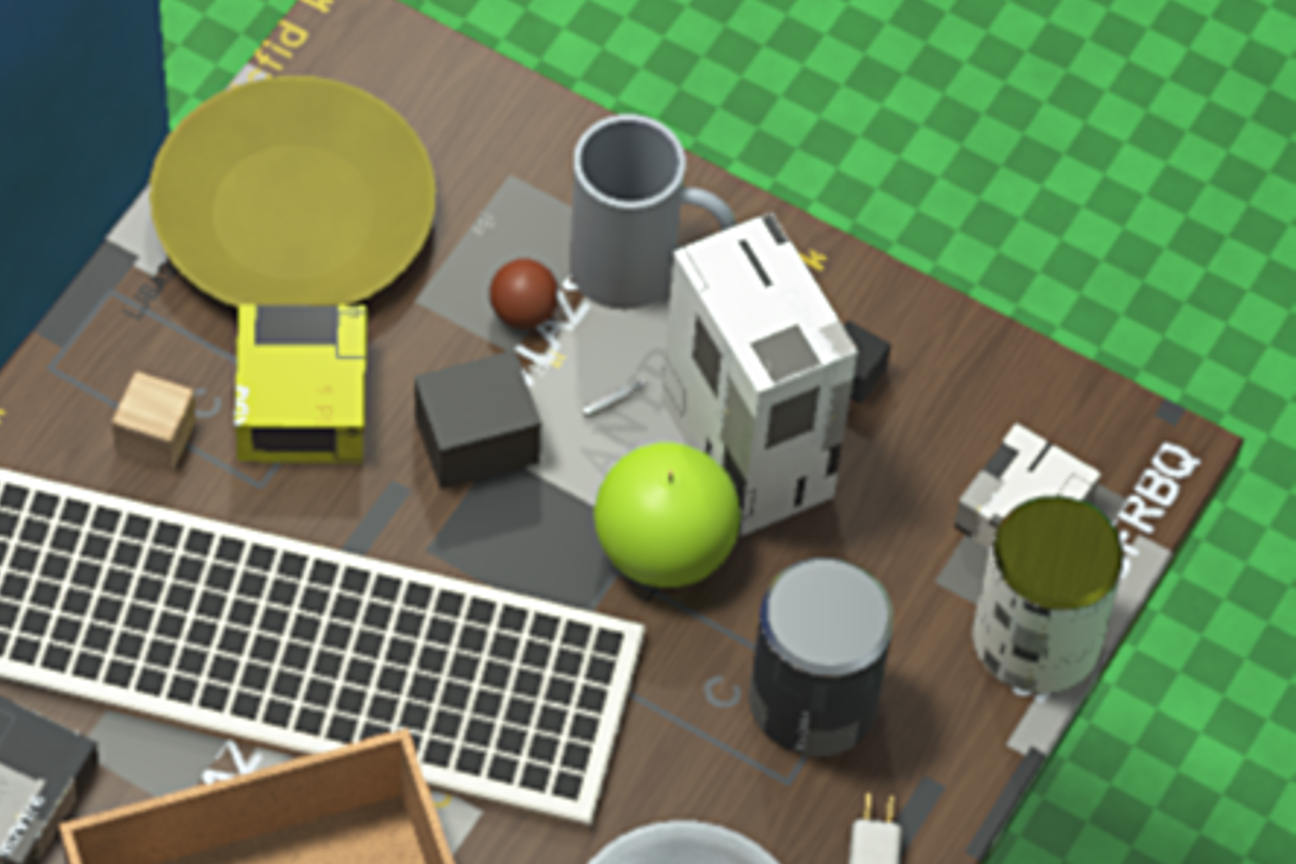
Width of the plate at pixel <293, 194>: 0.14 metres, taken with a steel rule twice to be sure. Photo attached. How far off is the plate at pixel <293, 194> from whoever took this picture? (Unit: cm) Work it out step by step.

True size = 14.0 cm, as given
Endpoints: (150, 191), (433, 191)
Apparent size = 433 - 150 = 283 px
Focal length ≈ 4540 px
Depth = focal length · true size / apparent size = 4540 · 14.0 / 283 = 224.6 cm
